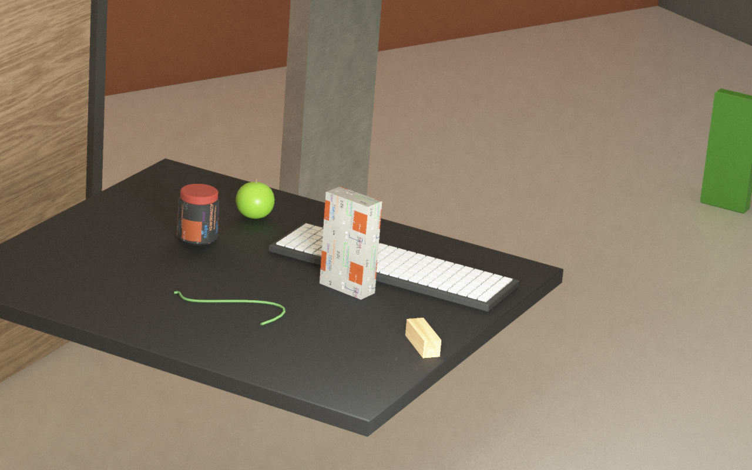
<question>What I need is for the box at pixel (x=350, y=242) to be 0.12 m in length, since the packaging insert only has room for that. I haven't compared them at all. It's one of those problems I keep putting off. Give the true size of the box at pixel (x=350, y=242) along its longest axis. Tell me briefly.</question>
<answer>0.18 m.</answer>
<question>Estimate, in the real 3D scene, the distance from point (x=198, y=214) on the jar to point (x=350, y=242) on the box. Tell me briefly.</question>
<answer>I get 0.32 m.</answer>
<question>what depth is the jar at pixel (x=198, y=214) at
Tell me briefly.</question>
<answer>Somewhere near 4.24 m.</answer>
